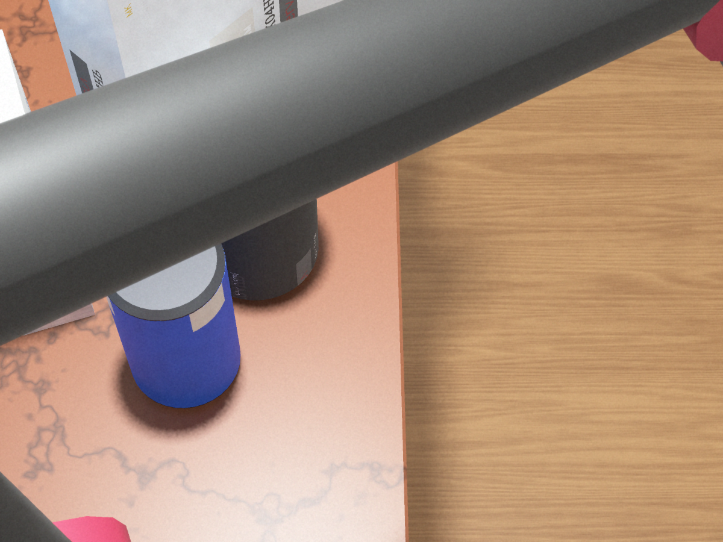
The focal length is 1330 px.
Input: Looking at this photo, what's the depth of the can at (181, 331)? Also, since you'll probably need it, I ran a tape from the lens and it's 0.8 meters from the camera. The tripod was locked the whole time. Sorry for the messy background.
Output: 0.8 meters
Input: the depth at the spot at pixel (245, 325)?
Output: around 0.933 meters
